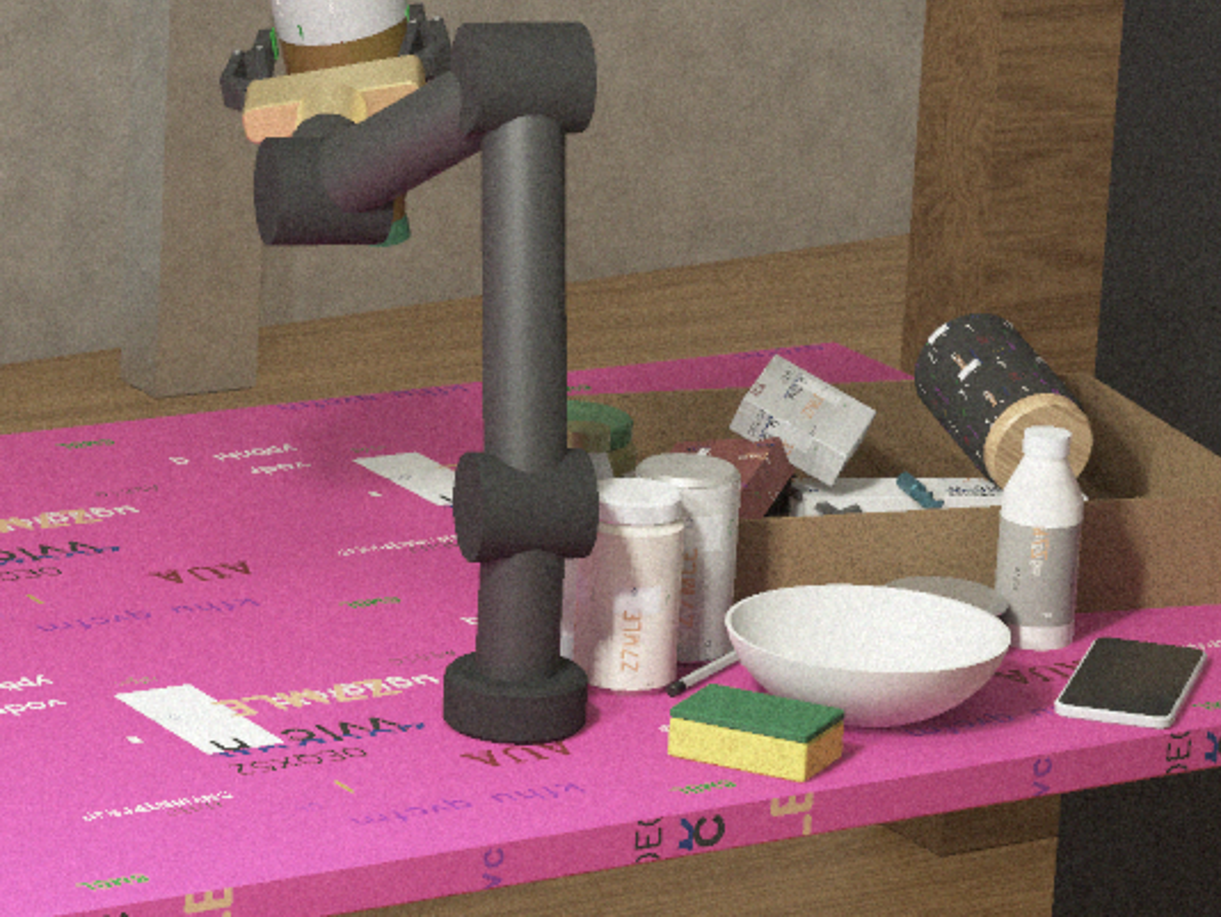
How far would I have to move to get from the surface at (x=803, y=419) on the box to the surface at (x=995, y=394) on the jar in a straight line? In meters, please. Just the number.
0.13
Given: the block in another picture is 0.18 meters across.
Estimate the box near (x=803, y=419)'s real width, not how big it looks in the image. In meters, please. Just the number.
0.08
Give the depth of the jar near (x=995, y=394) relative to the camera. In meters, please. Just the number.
4
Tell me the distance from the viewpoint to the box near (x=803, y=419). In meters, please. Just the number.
3.98
